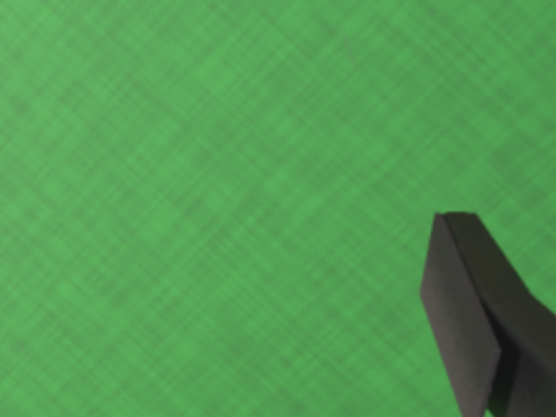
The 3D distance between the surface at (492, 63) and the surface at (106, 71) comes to 0.092 m.
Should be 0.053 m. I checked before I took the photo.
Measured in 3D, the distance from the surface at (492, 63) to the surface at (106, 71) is 0.053 m.
